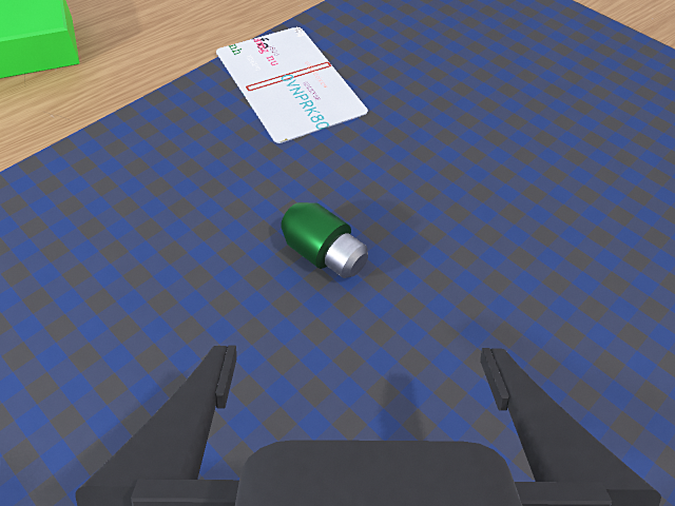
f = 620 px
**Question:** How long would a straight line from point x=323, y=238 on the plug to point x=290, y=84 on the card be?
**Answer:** The distance is about 4.9 inches.

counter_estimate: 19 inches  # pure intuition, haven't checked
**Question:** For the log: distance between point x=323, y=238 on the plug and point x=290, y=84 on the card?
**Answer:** Looks like 4.9 inches.

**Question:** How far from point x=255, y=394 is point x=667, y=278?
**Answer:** It's about 7.2 inches.

